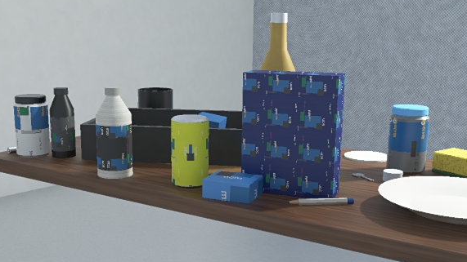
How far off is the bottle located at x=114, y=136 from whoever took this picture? about 109.3 centimeters
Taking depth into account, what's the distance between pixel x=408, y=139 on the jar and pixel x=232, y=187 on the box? about 38.7 centimeters
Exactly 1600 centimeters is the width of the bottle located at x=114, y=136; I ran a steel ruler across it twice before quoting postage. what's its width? It looks closer to 6.3 centimeters, so I'd double-check that 1600 centimeters.
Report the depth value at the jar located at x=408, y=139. about 113 centimeters
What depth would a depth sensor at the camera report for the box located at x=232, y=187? about 96.5 centimeters
